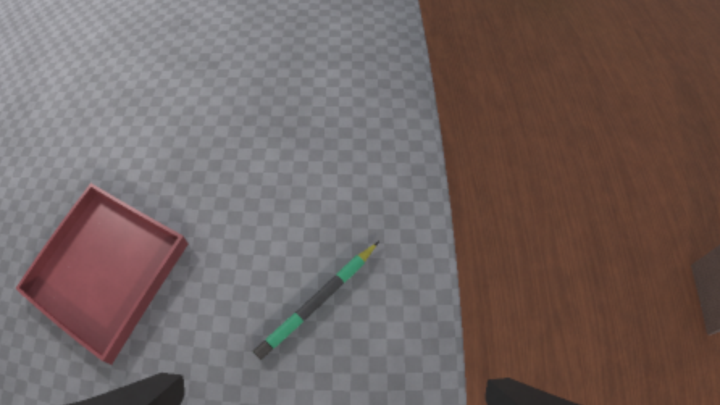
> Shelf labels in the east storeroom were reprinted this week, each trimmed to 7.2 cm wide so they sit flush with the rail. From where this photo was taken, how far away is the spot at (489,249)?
135.8 cm
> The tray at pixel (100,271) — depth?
36.6 cm
